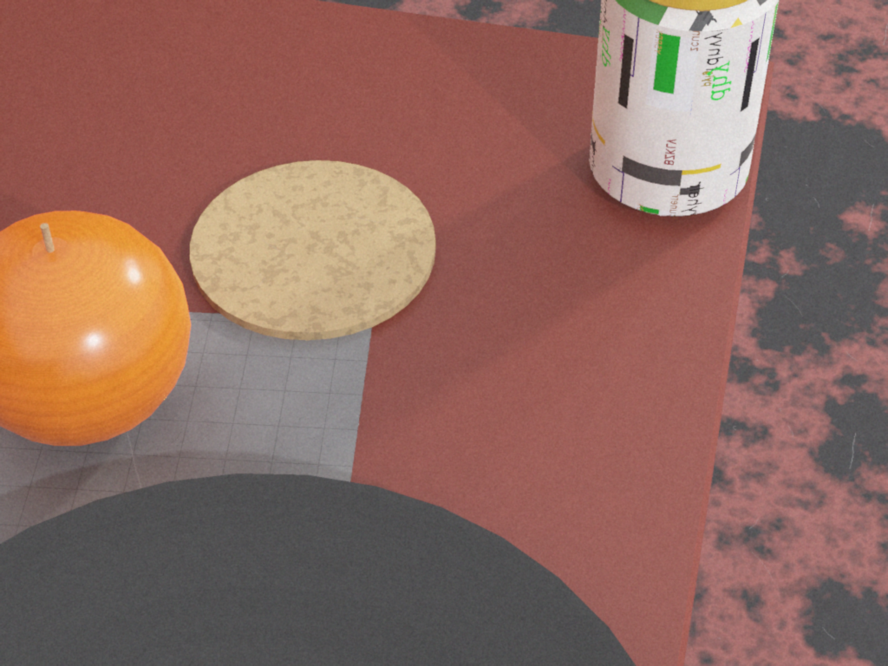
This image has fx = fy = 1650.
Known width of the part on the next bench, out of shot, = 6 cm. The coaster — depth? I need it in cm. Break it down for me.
True size ~ 9.0 cm
Edges: (190, 250), (434, 250)
Size in the image = 434 - 190 = 244 px
Depth = focal length * true size / size in the image = 1650 * 9.0 / 244 = 60.9 cm
